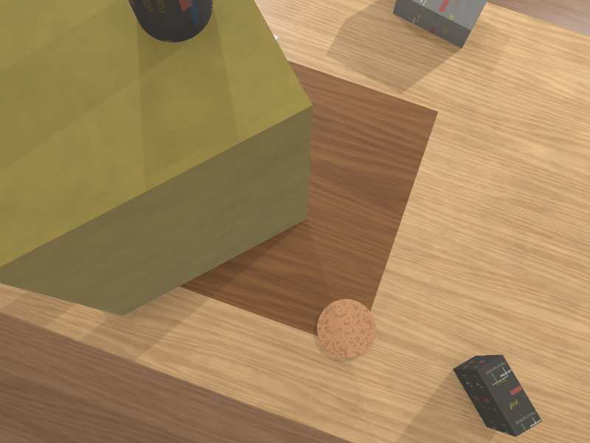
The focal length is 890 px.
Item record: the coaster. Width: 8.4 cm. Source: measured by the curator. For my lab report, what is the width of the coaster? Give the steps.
Physical size = 8.4 cm (your figure)
Answer: 8.4 cm
